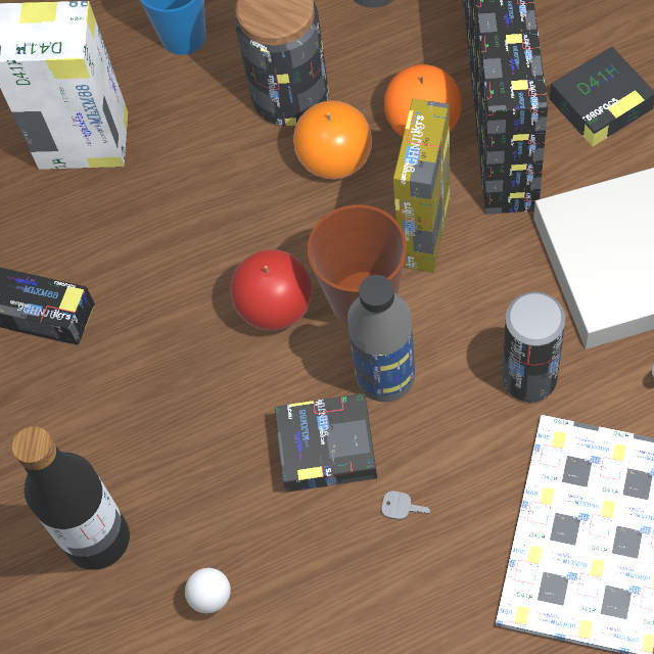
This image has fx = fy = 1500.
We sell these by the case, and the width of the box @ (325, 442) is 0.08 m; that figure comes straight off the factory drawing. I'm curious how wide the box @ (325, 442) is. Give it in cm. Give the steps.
Actual size = 8.0 cm (your figure)
No estimate is needed, so the answer is 8.0 cm.
